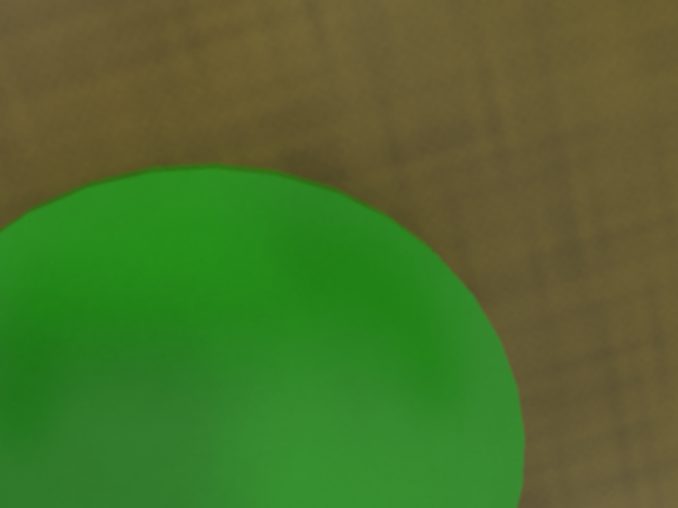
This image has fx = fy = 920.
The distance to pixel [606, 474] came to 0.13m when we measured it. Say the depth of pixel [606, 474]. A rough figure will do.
0.13m

